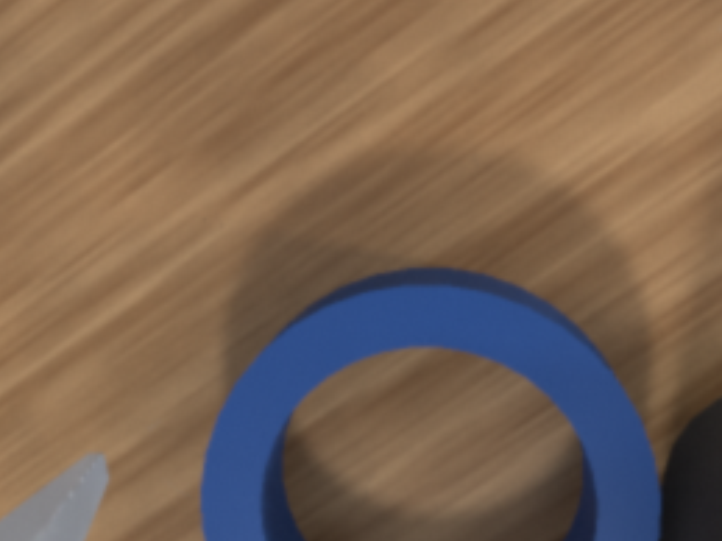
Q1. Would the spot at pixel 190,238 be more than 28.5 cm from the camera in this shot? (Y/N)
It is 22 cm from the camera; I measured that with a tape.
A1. N.

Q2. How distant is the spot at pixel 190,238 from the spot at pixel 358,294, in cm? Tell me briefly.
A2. 5.1 cm

